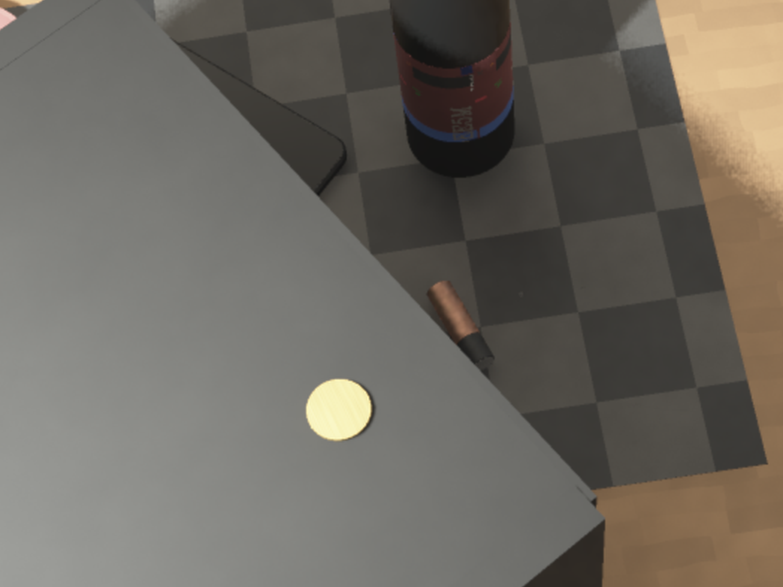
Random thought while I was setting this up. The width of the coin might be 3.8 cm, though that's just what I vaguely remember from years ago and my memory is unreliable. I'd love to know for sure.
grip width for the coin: 2.4 cm.
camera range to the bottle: 104.9 cm.
